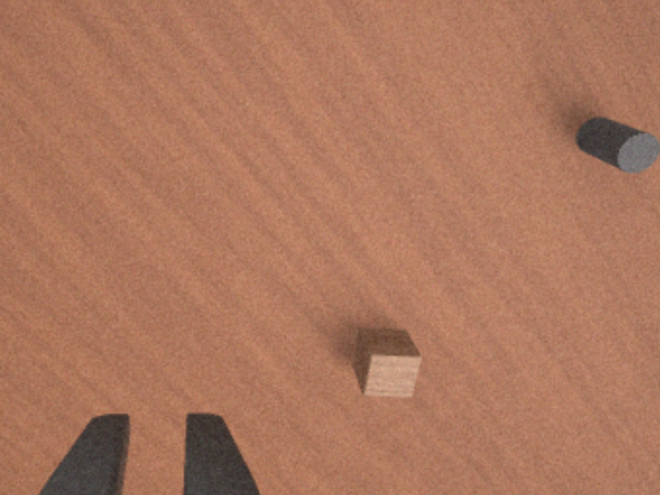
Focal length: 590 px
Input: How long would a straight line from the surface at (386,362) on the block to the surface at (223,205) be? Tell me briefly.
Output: Approximately 11.8 centimeters.
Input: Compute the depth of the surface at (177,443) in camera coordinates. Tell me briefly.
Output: It's about 35.3 centimeters away.
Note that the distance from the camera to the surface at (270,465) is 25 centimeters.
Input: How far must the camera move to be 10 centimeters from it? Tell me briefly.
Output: That comes to 15 centimeters.
